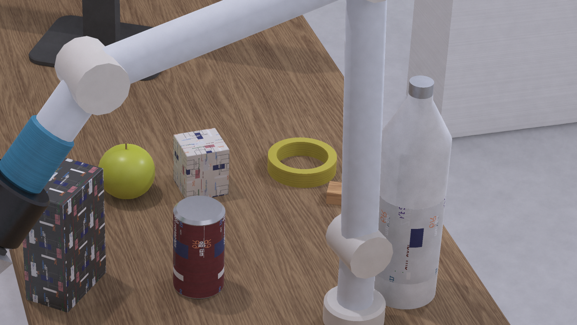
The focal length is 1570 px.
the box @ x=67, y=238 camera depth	1.9 metres
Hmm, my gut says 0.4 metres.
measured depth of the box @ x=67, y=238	1.9 metres
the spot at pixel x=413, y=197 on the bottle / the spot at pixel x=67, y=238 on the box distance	0.4 metres
